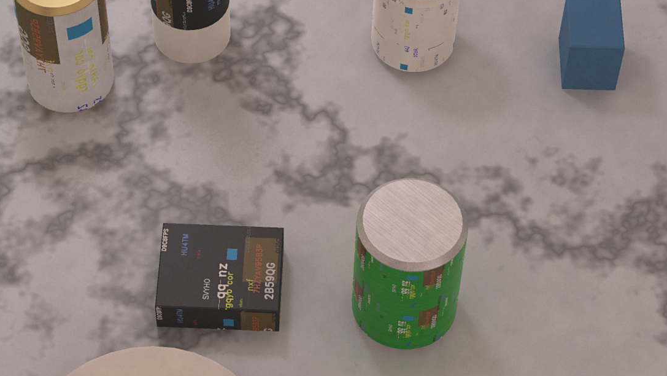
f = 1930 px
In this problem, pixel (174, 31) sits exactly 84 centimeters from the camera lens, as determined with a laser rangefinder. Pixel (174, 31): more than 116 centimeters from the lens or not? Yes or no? no
